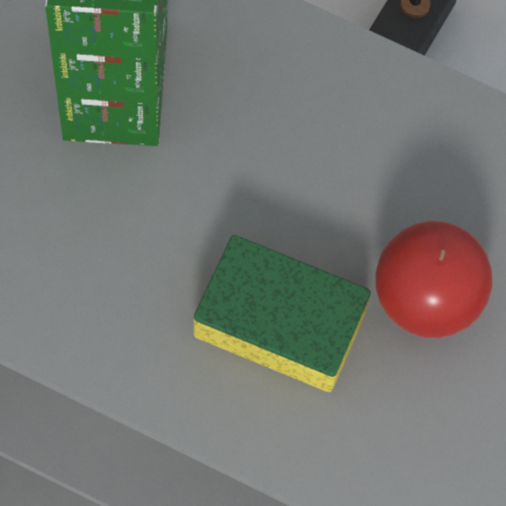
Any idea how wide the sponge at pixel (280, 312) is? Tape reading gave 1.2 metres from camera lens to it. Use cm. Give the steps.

Depth = 120.0 cm (your figure)
Opposite edges: (208, 283), (352, 342)
Apparent size = sqrt((352 - 208)^2 + (342 - 283)^2) = 156 px
Focal length ≈ 1810 px
Real size = depth * apparent size / focal length = 120.0 * 156 / 1810 = 10.3 cm
